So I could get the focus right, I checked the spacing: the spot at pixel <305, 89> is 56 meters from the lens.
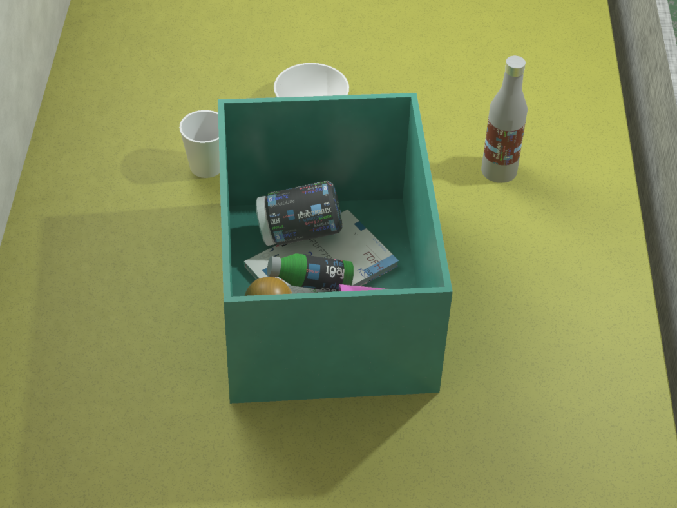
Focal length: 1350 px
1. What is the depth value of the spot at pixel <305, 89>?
I think there's been a mix-up: it looks like 2.36 meters, not 56 meters.
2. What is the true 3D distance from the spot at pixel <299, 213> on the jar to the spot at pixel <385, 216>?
approximately 0.18 meters
